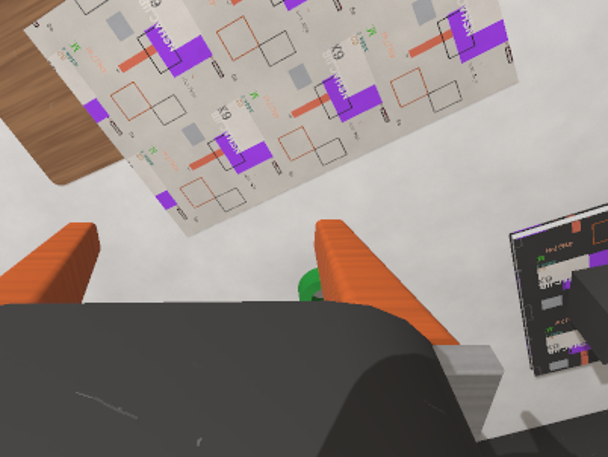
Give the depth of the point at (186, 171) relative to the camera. 15.6 in.
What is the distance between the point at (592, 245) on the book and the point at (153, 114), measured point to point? 16 in.
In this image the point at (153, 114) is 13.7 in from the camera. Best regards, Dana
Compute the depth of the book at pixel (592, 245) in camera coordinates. 18 in.
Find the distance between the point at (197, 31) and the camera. 12.5 in.
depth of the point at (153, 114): 13.7 in.
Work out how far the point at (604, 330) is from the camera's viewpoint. 17.4 in.
